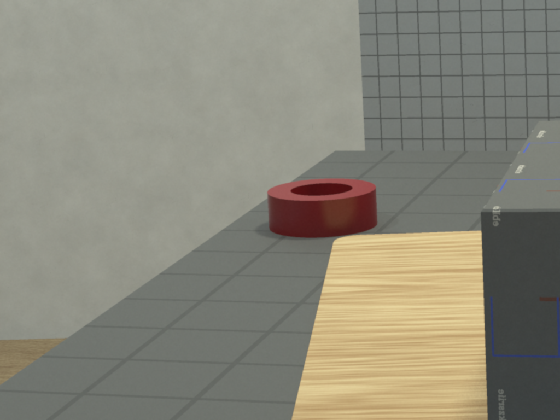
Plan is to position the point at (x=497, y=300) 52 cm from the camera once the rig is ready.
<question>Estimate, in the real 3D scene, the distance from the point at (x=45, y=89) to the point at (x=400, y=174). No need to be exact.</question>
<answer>205 cm</answer>
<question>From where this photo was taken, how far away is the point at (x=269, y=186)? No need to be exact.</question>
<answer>312 cm</answer>
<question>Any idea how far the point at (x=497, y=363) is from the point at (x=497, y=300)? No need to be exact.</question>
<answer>2 cm</answer>
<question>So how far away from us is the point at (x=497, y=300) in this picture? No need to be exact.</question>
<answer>62 cm</answer>
